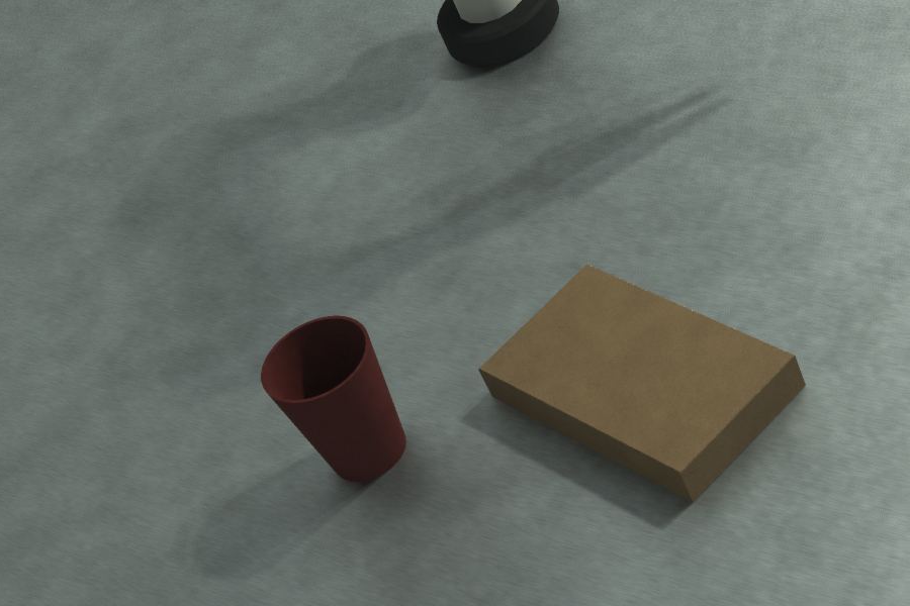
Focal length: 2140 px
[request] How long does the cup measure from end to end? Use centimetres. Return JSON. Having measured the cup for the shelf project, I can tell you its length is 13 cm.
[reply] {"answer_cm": 13}
